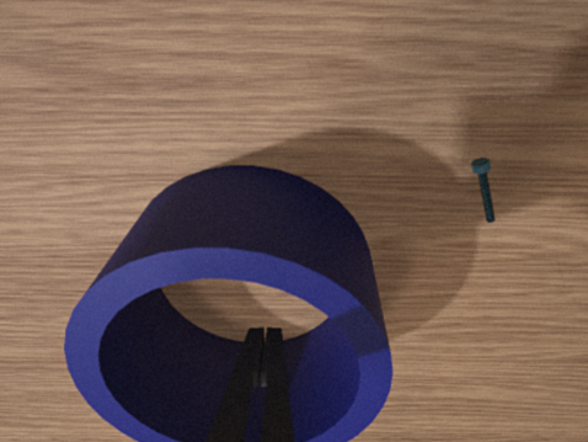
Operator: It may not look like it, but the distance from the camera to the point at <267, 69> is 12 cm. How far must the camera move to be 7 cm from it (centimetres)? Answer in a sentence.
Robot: Going by the figure you gave, it's 5 cm.
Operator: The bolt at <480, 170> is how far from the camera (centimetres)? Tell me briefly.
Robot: 12.8 cm.
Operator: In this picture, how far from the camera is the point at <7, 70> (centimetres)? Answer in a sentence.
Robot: The camera is 12.4 cm from the point at <7, 70>.
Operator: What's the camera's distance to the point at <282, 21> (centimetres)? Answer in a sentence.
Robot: It's 11.3 cm away.
